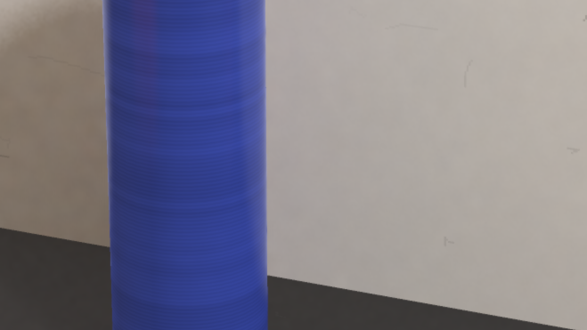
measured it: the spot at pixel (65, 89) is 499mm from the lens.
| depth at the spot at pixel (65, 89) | 499mm |
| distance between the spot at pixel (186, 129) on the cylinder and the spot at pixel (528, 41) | 66mm |
